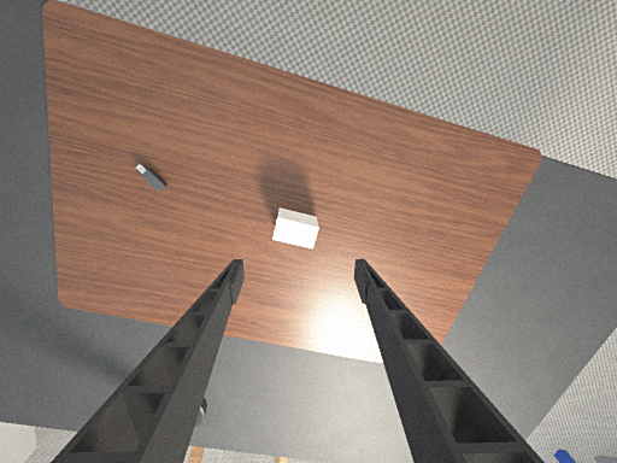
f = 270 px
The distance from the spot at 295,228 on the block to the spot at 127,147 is 25.2 cm.
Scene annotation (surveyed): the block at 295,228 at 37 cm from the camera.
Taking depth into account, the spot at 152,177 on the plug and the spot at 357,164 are 28.3 cm apart.
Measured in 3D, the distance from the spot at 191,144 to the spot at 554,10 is 154.7 cm.
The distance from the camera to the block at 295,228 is 37 cm.
